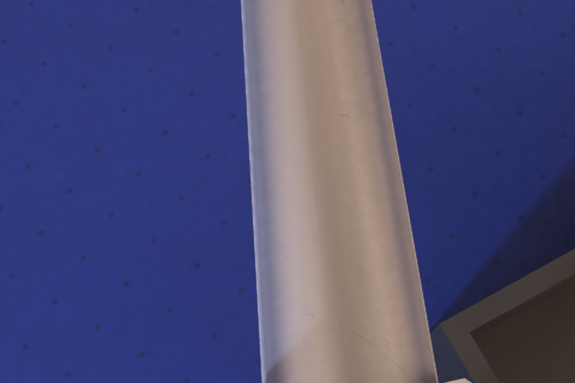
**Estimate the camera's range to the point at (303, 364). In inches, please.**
9.2 in

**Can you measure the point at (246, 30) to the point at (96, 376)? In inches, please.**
19.6 in

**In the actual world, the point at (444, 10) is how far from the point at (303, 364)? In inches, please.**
25.8 in

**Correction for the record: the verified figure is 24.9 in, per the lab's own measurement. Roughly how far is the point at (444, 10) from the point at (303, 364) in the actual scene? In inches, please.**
24.9 in

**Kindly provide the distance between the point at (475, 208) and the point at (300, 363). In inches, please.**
22 in

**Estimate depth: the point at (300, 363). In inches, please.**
8.9 in

